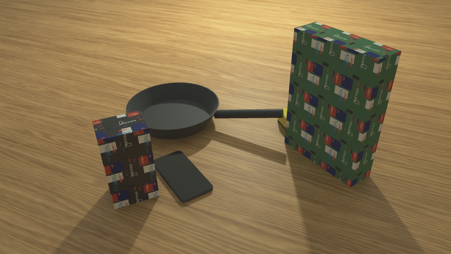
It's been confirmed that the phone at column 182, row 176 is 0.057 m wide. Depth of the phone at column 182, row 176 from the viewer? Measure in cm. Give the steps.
Real size ≈ 5.7 cm (given)
Edge pixels: (168, 186), (195, 165)
Size in the image = √((195 - 168)² + (186 - 165)²) = 34 px
Focal length ≈ 380 px
Distance = focal length × real size / size in the image = 380 × 5.7 / 34 = 63.7 cm
